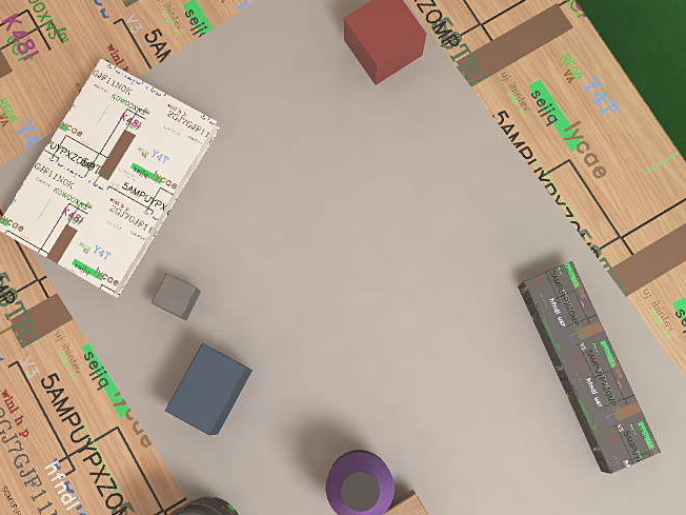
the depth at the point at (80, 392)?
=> 0.907 meters
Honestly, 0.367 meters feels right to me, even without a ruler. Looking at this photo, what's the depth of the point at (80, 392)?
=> 0.907 meters
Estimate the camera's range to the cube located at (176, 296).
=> 0.889 meters
